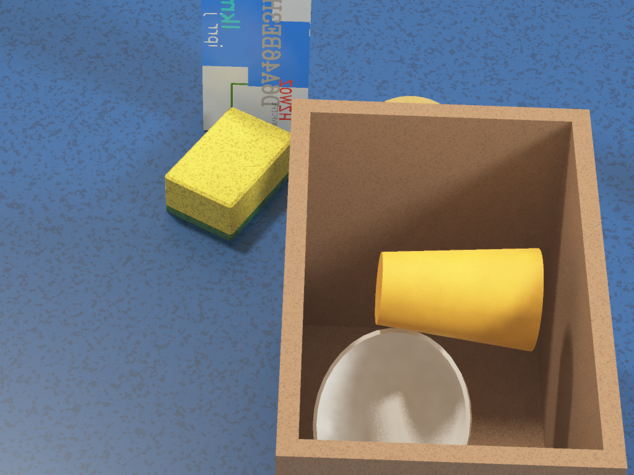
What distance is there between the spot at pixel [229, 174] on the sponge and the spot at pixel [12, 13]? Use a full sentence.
Taking depth into account, the spot at pixel [229, 174] on the sponge and the spot at pixel [12, 13] are 1 ft apart.

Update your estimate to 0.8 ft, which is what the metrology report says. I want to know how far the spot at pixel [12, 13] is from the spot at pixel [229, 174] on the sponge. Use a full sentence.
Taking depth into account, the spot at pixel [229, 174] on the sponge and the spot at pixel [12, 13] are 0.8 ft apart.

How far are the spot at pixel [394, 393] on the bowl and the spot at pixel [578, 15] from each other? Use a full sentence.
The spot at pixel [394, 393] on the bowl and the spot at pixel [578, 15] are 1.4 ft apart.

